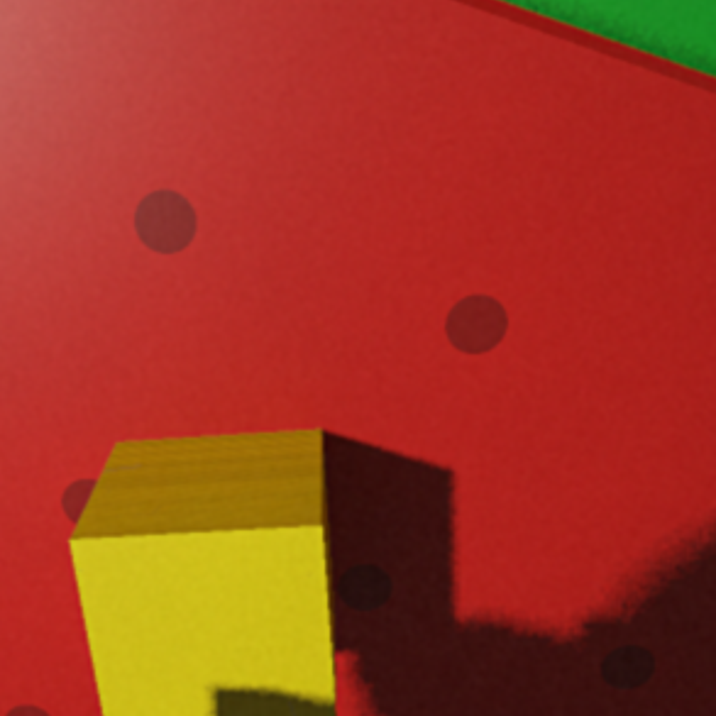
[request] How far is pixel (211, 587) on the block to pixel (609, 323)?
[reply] Roughly 70 mm.
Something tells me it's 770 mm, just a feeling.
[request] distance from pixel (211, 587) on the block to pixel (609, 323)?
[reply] Roughly 70 mm.
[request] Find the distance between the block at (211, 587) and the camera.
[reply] Roughly 126 mm.
